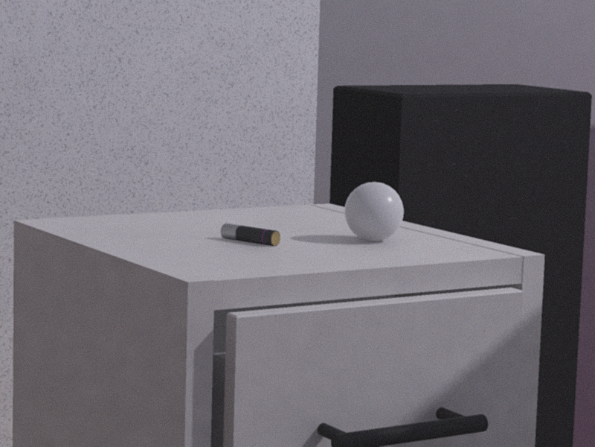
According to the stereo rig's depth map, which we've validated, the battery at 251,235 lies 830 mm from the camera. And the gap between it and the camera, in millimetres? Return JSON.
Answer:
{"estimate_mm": 830}
